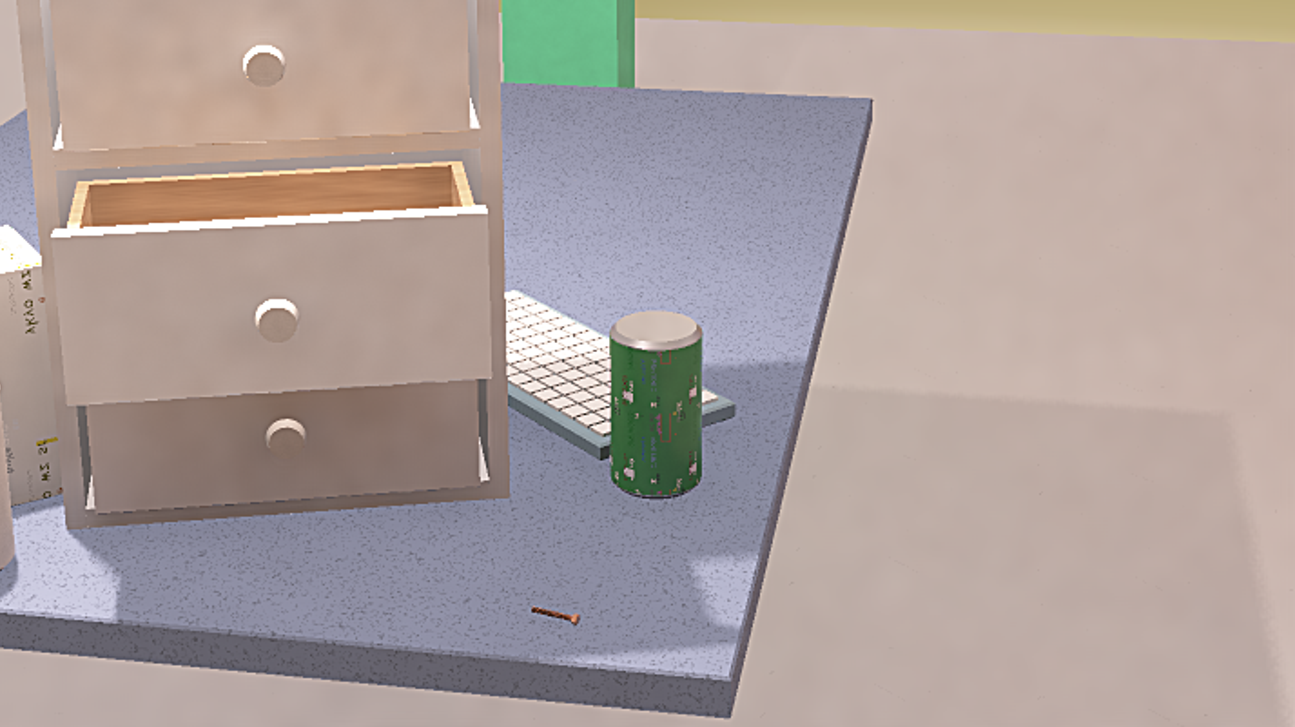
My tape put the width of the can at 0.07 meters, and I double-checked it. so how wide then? 0.07 meters
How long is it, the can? roughly 0.14 meters
